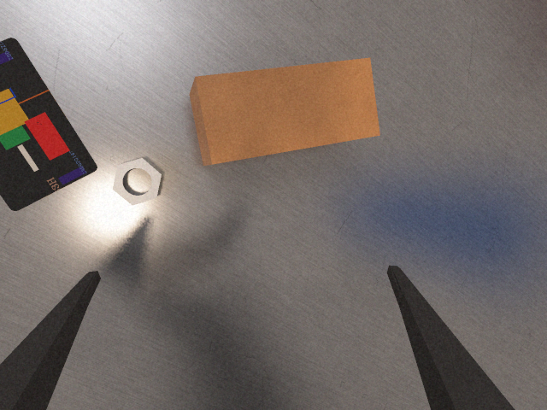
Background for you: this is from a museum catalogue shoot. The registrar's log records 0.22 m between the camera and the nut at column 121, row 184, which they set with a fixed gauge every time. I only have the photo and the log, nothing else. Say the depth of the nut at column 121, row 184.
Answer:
0.22 m
